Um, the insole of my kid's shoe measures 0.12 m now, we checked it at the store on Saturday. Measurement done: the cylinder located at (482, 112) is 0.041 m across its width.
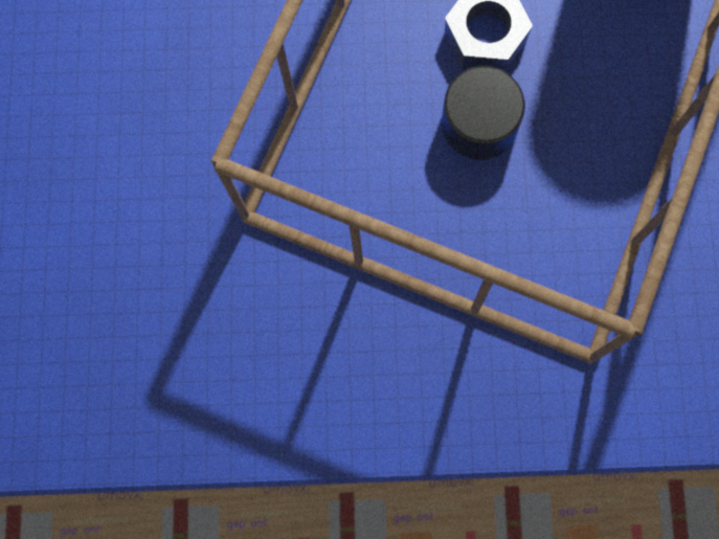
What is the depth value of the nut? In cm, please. about 64.8 cm
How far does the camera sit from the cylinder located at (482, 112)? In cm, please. about 60.7 cm
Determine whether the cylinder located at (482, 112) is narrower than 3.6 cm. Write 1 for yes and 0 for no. 0
